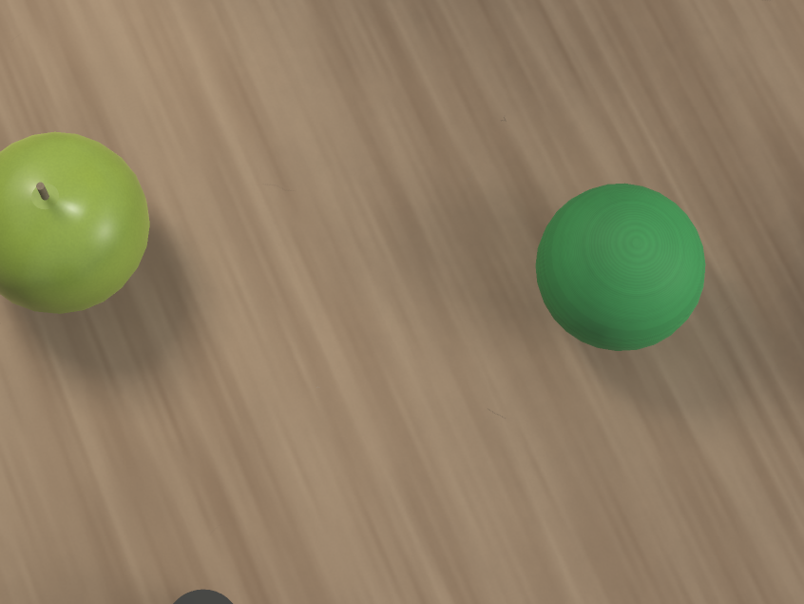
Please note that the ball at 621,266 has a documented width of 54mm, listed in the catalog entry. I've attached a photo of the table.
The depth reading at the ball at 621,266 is 499mm.
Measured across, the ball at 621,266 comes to 54mm.
